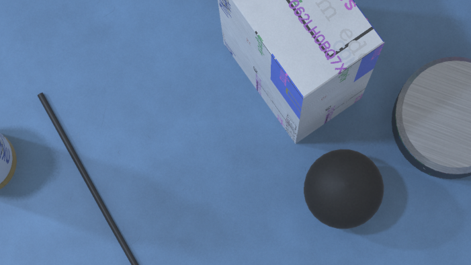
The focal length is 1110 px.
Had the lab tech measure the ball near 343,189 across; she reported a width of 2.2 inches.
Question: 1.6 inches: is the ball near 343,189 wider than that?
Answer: Yes.

